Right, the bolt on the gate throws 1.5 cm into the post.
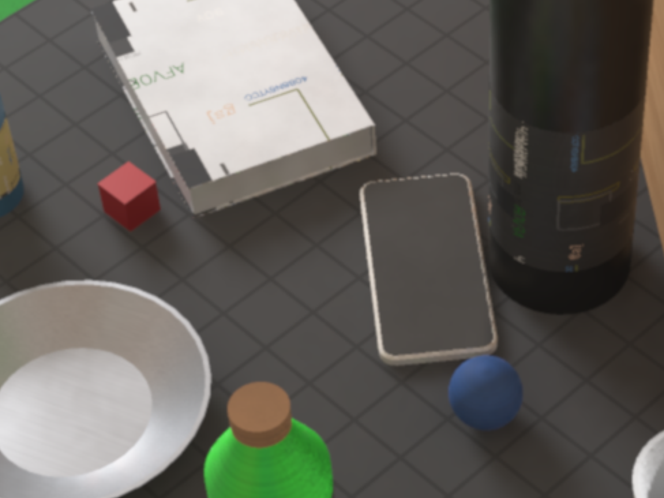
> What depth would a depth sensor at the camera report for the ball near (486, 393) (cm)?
111.7
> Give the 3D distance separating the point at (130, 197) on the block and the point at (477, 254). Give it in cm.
21.9
